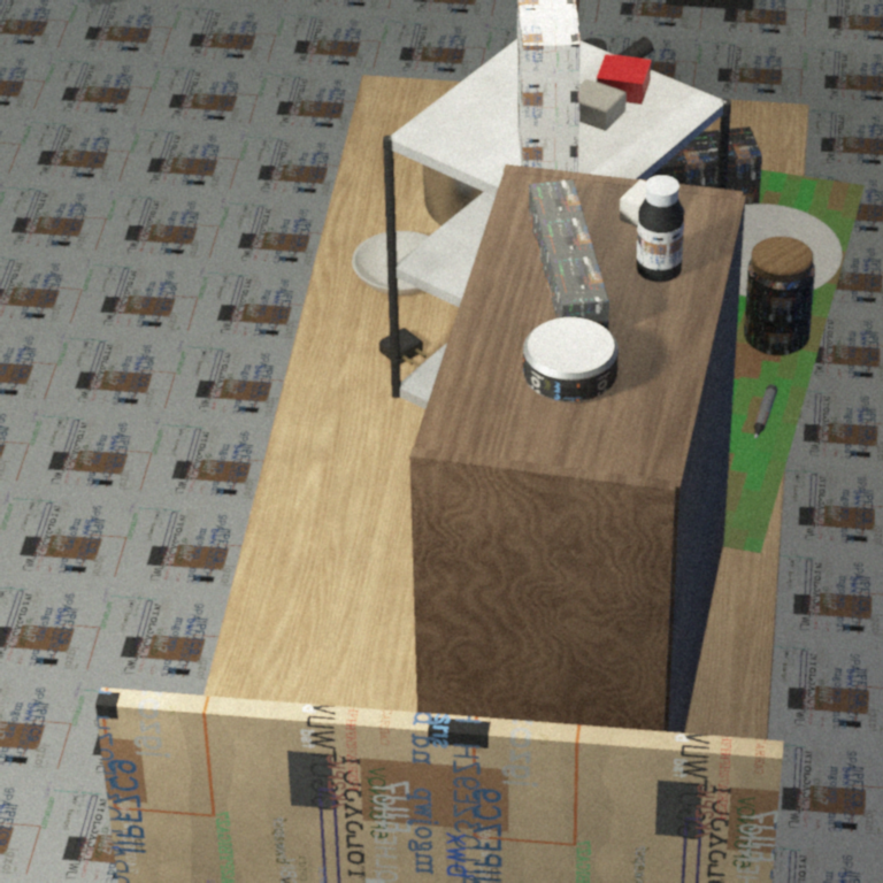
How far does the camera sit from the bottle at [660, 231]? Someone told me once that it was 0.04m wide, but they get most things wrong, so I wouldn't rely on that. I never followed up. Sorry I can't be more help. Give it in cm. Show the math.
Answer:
Real size: about 4.1 cm
Opposite edges: (638, 229), (683, 229)
Size in the image = 683 - 638 = 45 px
Focal length: about 3100 px
Distance from the camera = focal length * real size / size in the image = 3100 * 4.1 / 45 = 282.4 cm
